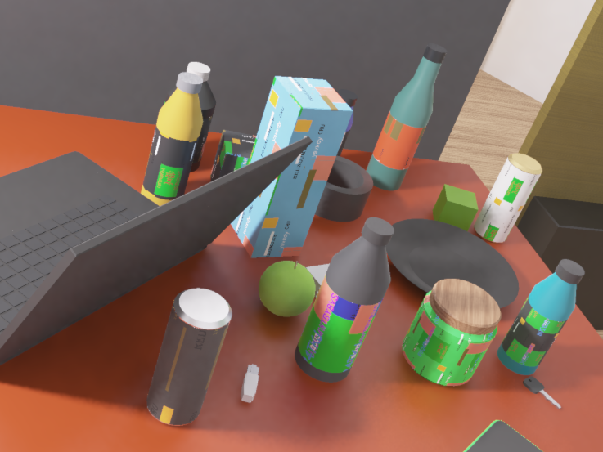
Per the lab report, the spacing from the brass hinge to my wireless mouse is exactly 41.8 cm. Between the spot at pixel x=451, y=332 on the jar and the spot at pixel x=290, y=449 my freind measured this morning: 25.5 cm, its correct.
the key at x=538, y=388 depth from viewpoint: 112.7 cm
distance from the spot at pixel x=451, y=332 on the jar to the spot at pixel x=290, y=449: 25.5 cm
